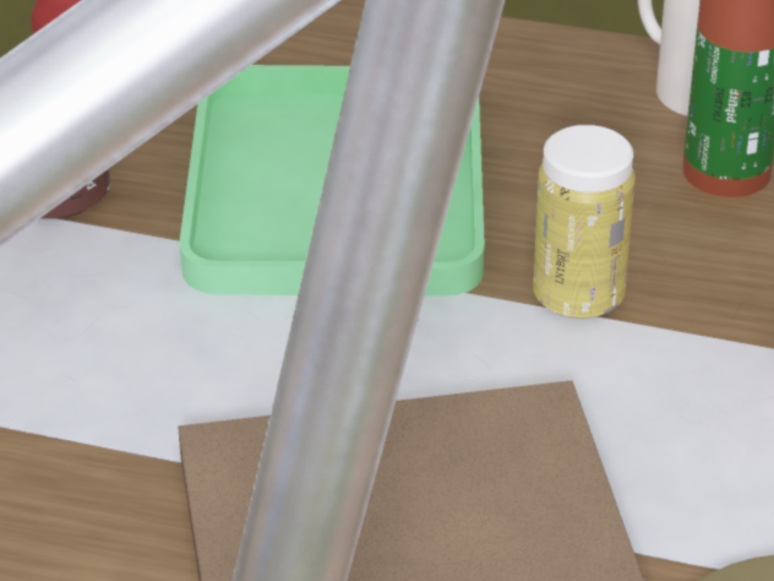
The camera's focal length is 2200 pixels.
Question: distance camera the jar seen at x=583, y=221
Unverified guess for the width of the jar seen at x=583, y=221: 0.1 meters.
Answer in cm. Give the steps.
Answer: Actual size ≈ 5.9 cm
Endpoints: (536, 218), (629, 225)
Size in the image = √((629 - 536)² + (225 - 218)²) = 93 px
Distance = focal length × actual size / size in the image = 2200 × 5.9 / 93 = 139.6 cm
